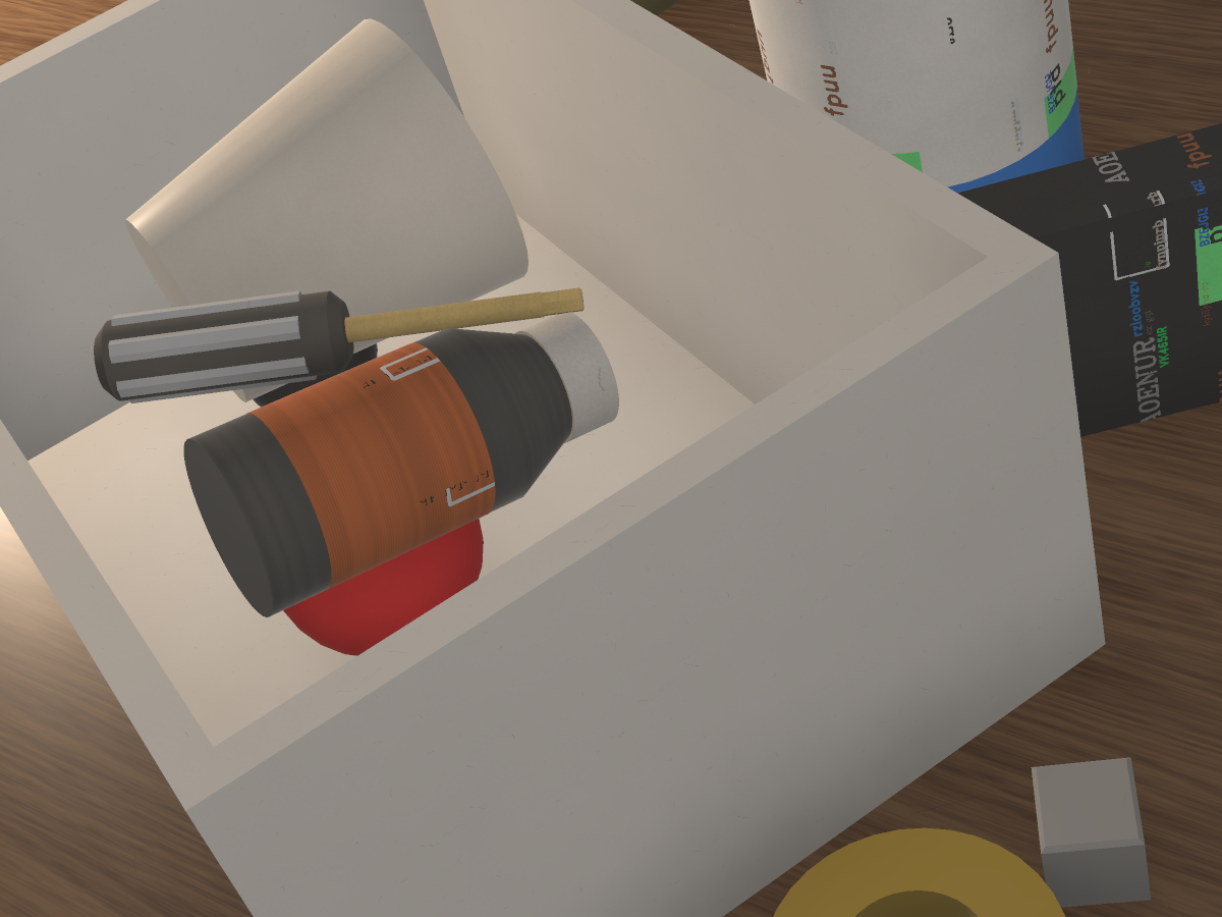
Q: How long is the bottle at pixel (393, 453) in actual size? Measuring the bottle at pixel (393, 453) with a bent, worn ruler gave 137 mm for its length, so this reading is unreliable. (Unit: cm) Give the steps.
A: Depth: about 47.3 cm
Edges: (211, 535), (605, 352)
Size in the image = sqrt((605 - 211)^2 + (535 - 352)^2) = 434 px
Focal length: about 1970 px
Actual size = depth * size in the image / focal length = 47.3 * 434 / 1970 = 10.4 cm
